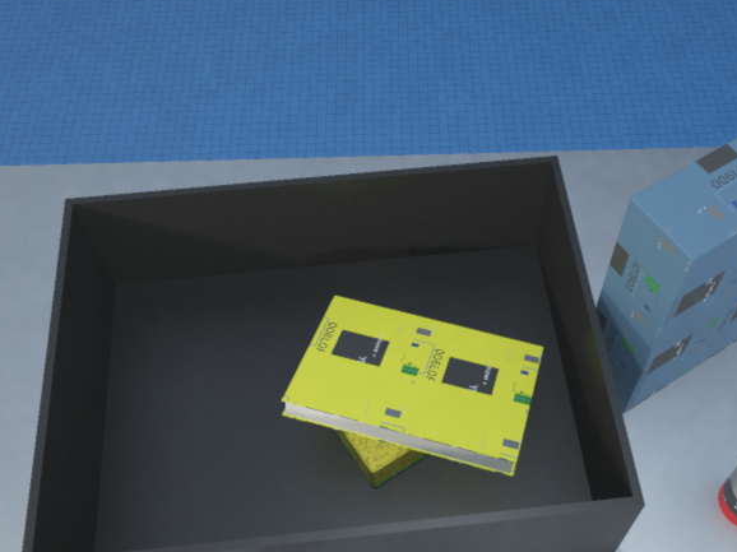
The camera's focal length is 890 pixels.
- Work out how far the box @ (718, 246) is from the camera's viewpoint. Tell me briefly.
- Close to 548 mm.
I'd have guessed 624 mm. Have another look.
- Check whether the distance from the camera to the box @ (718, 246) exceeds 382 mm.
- Yes
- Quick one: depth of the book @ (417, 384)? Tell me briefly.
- Depth: 674 mm.
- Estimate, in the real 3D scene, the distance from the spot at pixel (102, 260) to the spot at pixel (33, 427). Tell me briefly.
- Roughly 152 mm.
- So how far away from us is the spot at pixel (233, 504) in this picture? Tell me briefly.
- Somewhere near 702 mm.
